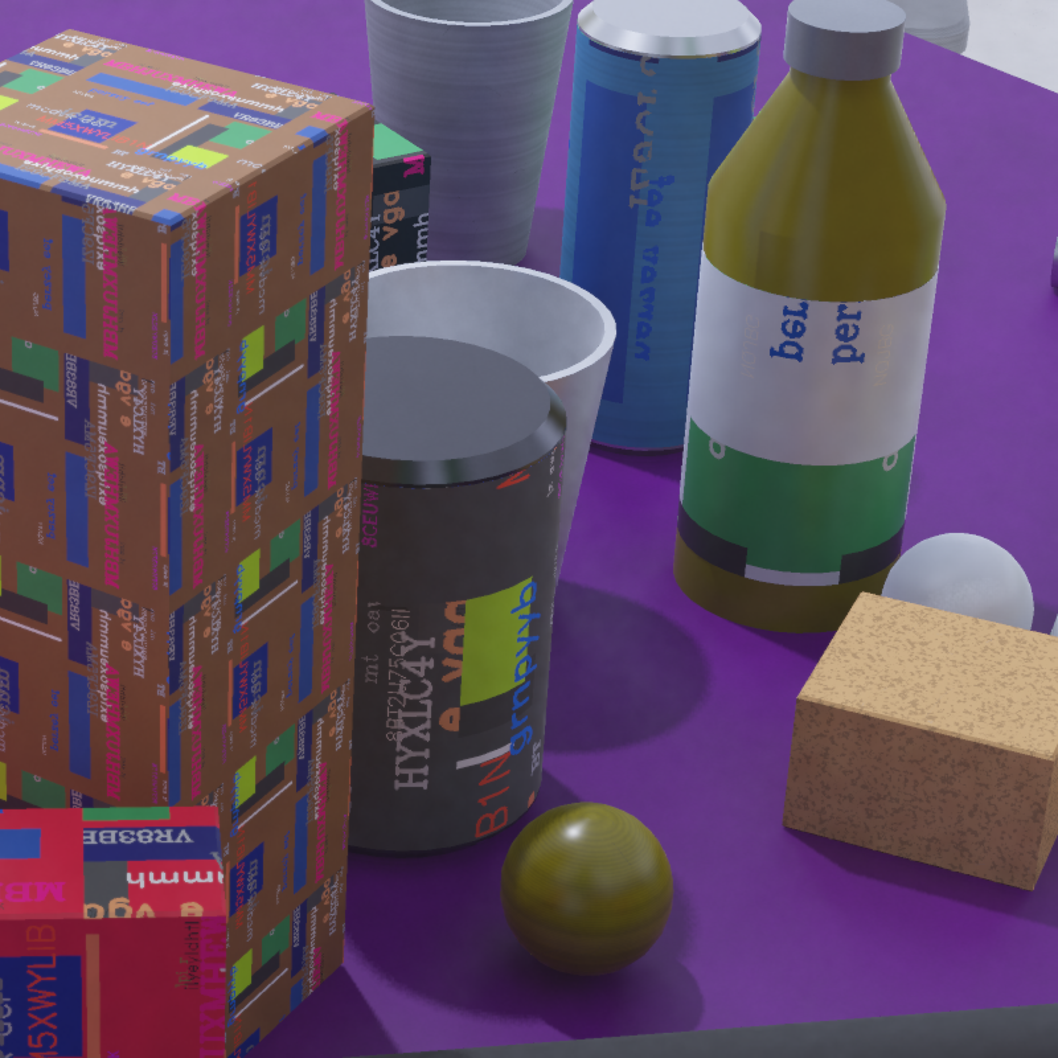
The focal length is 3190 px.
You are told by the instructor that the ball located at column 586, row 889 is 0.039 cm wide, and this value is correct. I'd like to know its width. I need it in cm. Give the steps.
0.039 cm can't be right, so I'll go by the picture.
Distance ≈ 72.6 cm
Edges: (525, 827), (647, 950)
Size in pixels = sqrt((647 - 525)^2 + (950 - 827)^2) = 173 px
Real size = distance * size in pixels / focal length = 72.6 * 173 / 3190 = 3.9 cm
